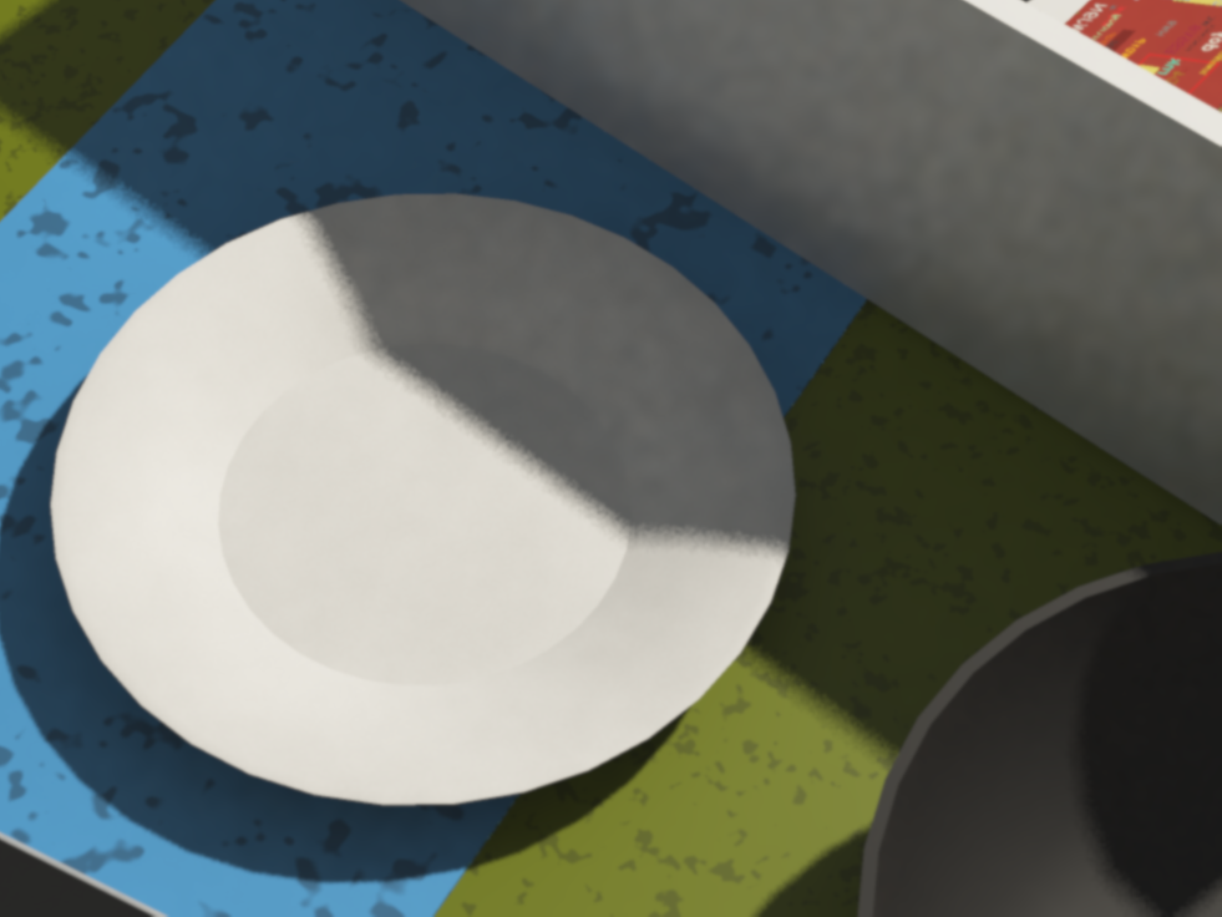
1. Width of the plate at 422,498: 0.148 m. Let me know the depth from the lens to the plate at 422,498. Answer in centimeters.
Roughly 54.8 centimeters
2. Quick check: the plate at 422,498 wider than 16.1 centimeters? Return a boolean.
False
